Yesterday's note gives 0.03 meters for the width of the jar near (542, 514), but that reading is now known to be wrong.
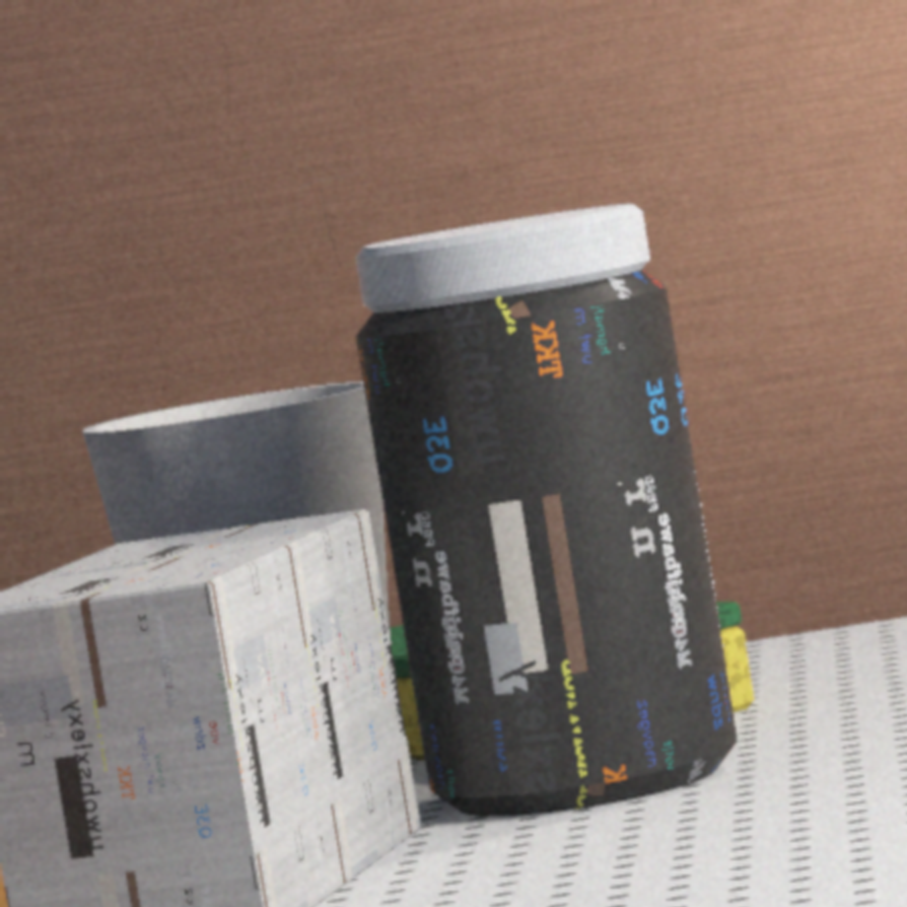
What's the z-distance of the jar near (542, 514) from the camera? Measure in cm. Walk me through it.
True size ~ 7.2 cm
Edges: (390, 539), (696, 490)
Size in the image = sqrt((696 - 390)**2 + (539 - 490)**2) = 310 px
Focal length ~ 4920 px
Depth = focal length * true size / size in the image = 4920 * 7.2 / 310 = 114.3 cm
